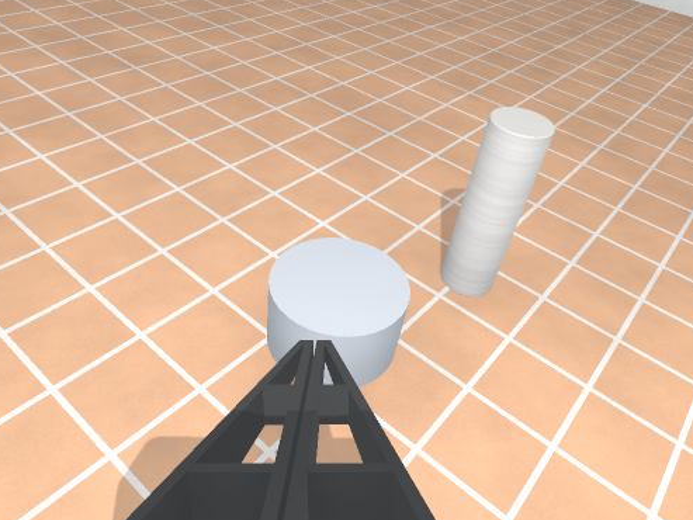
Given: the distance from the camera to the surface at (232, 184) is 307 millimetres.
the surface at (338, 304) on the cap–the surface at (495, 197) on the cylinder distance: 80 millimetres
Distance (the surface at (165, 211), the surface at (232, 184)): 43 millimetres
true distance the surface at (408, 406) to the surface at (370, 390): 16 millimetres
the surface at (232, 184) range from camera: 307 millimetres
